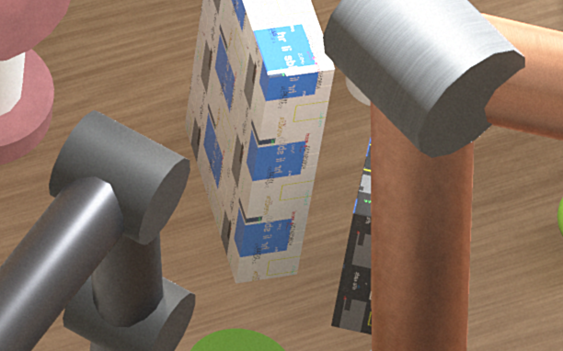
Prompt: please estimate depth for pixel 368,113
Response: About 3.68 m.

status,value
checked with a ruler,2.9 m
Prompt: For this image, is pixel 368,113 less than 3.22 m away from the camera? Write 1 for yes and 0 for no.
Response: 1

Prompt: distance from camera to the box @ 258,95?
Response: About 2.65 m.

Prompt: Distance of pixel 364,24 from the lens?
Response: About 2.27 m.

